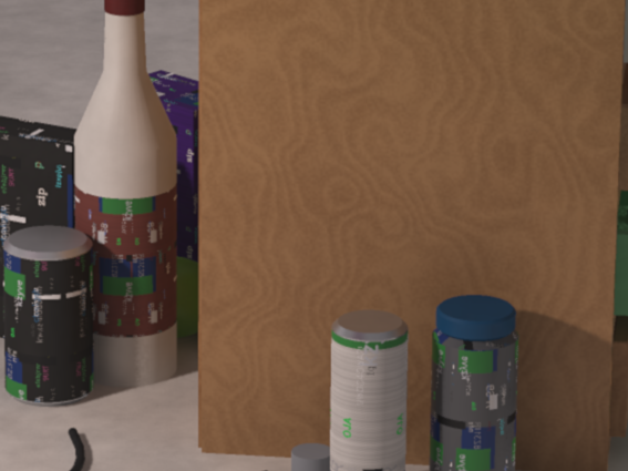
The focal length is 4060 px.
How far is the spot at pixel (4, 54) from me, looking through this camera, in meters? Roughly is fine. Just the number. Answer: 3.8
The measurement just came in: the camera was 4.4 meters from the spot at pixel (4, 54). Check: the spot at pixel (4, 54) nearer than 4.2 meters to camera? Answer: No
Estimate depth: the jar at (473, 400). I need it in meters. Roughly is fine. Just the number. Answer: 3.2
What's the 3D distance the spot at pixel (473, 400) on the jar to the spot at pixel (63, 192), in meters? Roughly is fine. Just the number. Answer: 0.5
